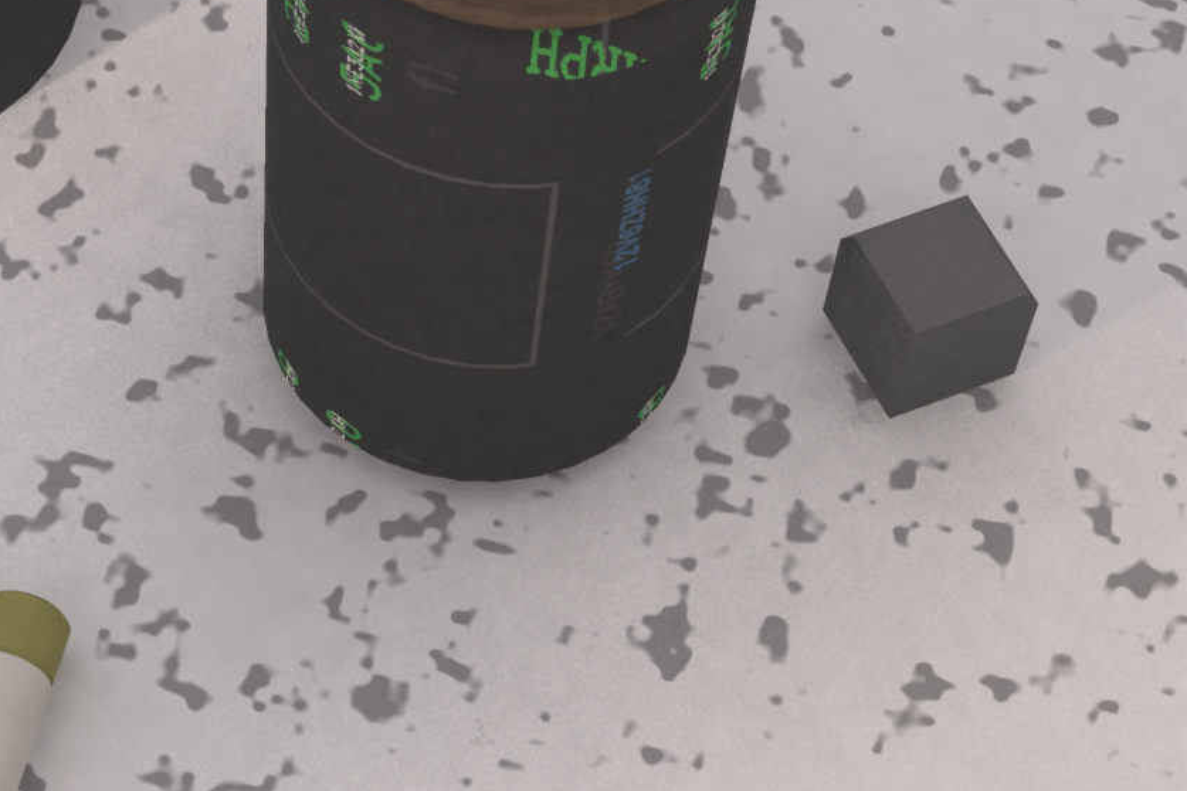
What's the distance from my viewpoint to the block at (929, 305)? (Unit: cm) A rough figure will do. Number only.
51
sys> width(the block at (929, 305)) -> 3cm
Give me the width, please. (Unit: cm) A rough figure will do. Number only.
3
